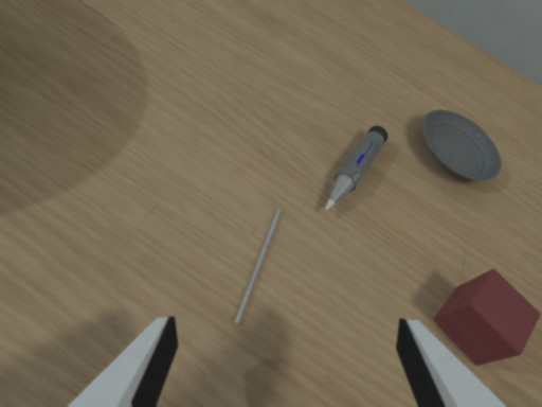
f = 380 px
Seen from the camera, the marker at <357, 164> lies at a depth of 266 mm.
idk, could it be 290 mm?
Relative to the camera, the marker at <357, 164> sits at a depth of 266 mm.
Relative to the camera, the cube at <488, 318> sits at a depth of 206 mm.
